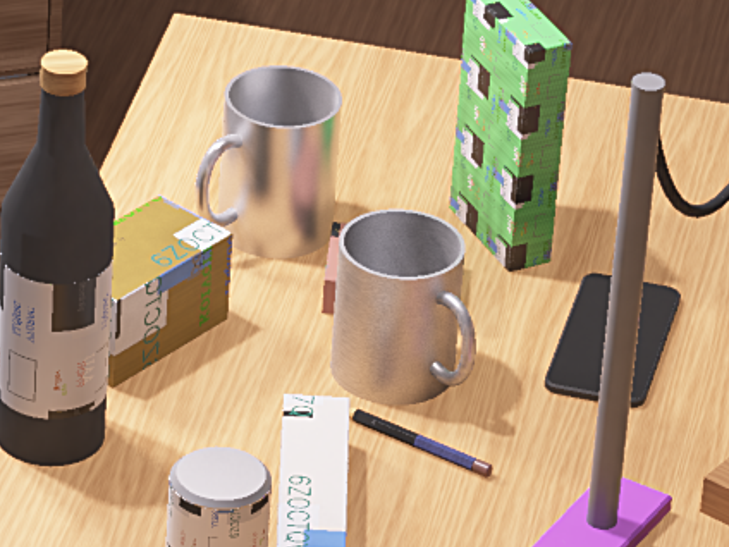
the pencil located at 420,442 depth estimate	3.76 metres
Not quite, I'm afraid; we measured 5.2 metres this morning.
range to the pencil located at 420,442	5.2 metres
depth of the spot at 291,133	5.38 metres
